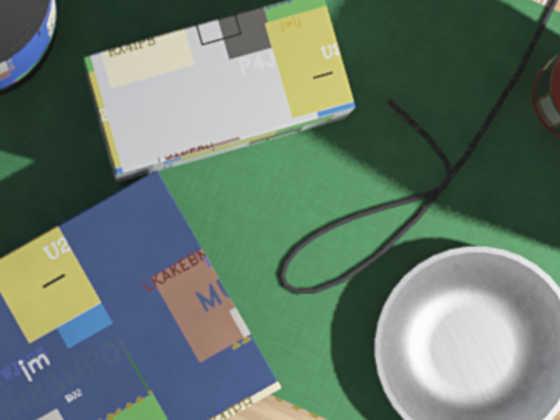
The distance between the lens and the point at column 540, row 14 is 1.6 metres.
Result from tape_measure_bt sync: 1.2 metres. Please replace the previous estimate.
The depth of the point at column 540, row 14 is 1.2 metres.
